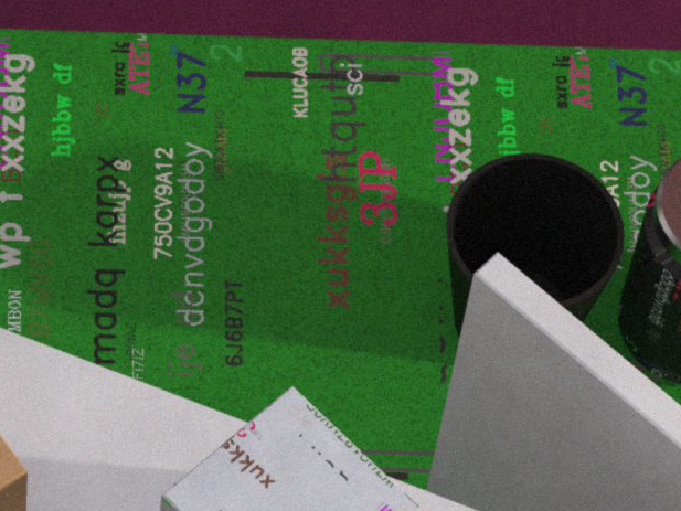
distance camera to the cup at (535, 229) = 2.06 metres.
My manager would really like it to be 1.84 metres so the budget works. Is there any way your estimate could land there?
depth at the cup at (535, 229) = 2.06 metres.
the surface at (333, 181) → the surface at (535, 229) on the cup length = 0.11 metres.
